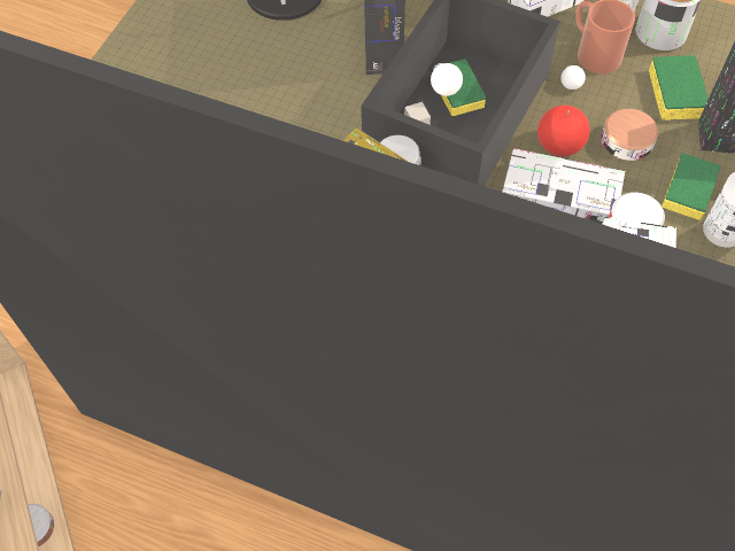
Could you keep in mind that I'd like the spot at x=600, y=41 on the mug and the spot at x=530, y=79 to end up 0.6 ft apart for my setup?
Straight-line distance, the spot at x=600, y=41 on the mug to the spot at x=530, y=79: 0.5 ft.
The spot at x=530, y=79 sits 4.8 ft from the camera.
